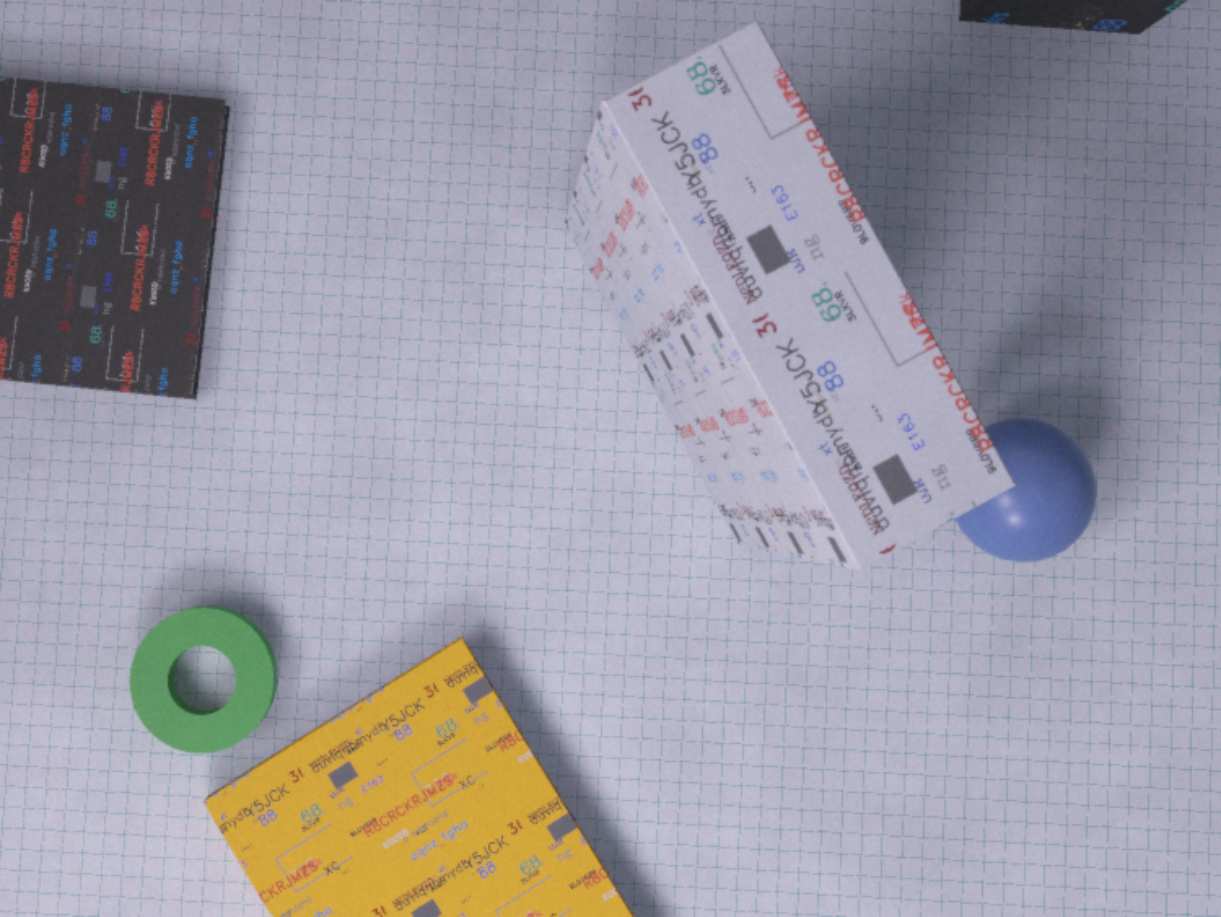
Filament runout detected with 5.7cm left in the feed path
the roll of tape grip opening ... 6.9cm
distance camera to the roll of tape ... 88.7cm
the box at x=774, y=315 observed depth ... 62.4cm
